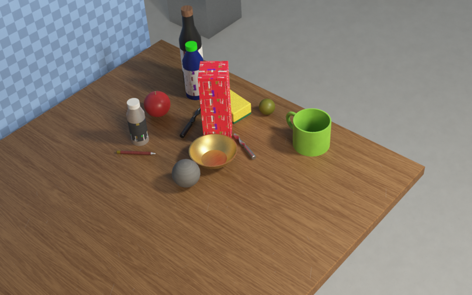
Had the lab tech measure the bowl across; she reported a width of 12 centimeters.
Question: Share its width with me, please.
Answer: 12 centimeters, as you mentioned.

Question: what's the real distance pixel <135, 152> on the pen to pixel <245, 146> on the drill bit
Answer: I get 28 centimeters.

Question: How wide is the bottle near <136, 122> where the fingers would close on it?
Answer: 4 centimeters wide.

